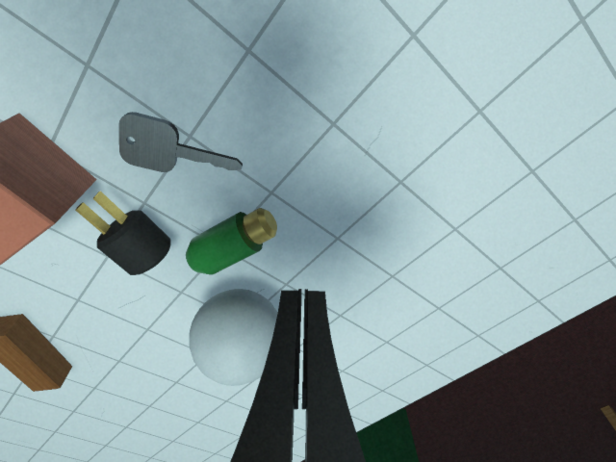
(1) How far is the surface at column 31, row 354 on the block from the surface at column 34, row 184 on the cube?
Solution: Around 158 mm.
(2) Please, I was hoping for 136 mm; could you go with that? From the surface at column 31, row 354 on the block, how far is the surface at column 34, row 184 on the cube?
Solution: Around 158 mm.
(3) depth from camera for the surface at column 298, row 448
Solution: Around 380 mm.
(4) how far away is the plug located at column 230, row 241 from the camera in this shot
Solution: Around 184 mm.
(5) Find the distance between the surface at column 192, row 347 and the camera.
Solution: Around 202 mm.
